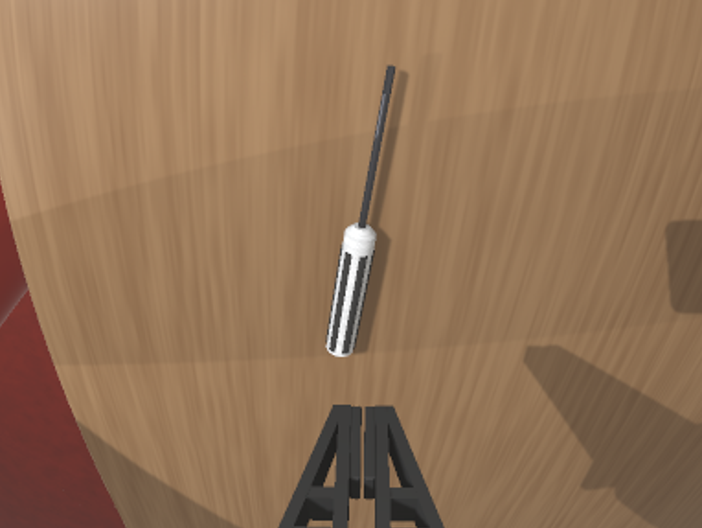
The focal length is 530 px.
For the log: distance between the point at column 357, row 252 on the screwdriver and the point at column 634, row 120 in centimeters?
~12.5 cm

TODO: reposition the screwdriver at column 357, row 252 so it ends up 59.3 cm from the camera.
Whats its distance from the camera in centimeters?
~20.6 cm

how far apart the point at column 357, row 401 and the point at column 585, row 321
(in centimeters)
~12.4 cm

